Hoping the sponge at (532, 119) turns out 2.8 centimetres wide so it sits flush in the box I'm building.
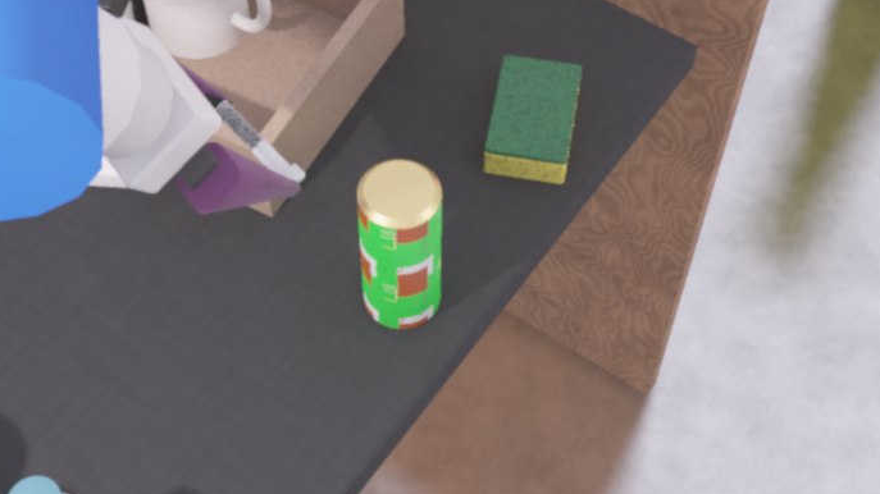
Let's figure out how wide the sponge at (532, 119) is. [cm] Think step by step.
Depth: about 104.7 cm
Opposite edges: (492, 112), (572, 125)
Size in pixels = sqrt((572 - 492)^2 + (125 - 112)^2) = 81 px
Focal length: about 1420 px
True size = depth * size in pixels / focal length = 104.7 * 81 / 1420 = 6.0 cm
